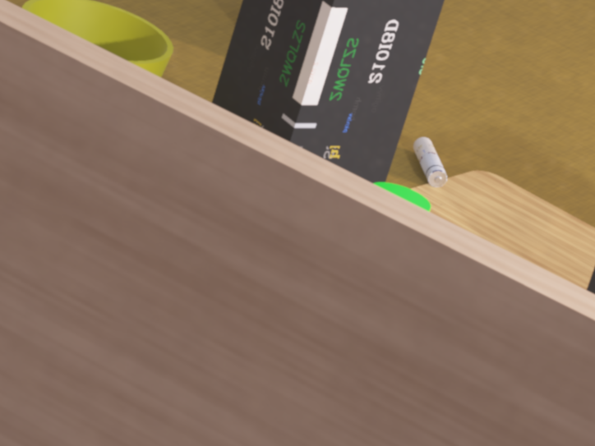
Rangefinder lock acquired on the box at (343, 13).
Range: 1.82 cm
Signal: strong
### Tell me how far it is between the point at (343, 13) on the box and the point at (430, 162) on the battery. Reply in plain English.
Looks like 0.25 m.

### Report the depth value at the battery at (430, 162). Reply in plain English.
The camera is 2.06 m from the battery at (430, 162).

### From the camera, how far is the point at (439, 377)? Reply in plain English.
Maybe 1.32 m.

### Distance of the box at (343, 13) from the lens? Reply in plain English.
Roughly 1.82 m. The 1.82 cm figure must have the wrong number or unit.

